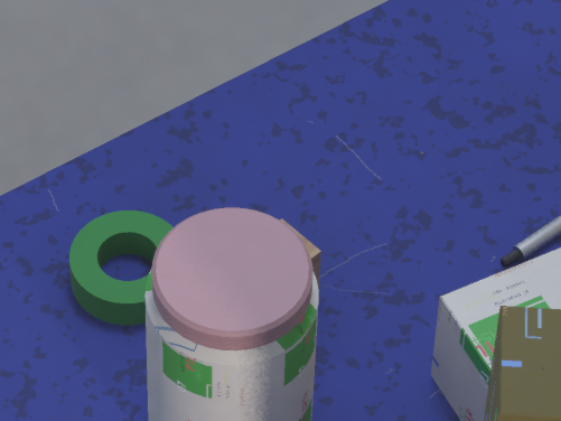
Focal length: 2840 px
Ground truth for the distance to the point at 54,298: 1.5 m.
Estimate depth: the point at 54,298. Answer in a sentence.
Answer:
It's 1.5 m.
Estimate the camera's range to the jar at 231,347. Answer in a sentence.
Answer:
The camera is 1.33 m from the jar at 231,347.
